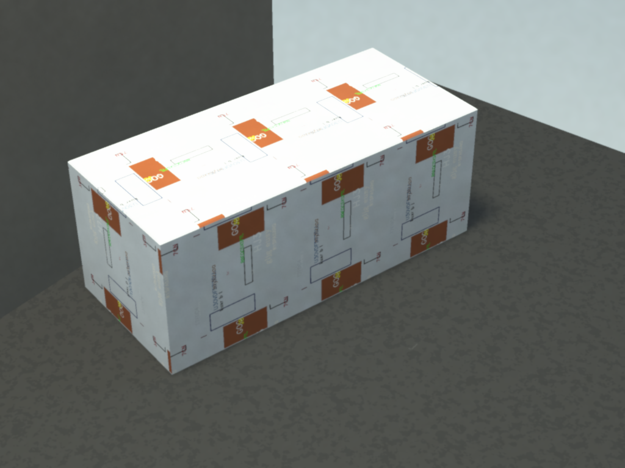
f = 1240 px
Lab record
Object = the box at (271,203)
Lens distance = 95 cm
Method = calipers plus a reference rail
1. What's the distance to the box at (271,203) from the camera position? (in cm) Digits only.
95
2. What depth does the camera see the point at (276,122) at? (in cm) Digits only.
103
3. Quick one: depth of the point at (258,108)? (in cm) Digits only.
105
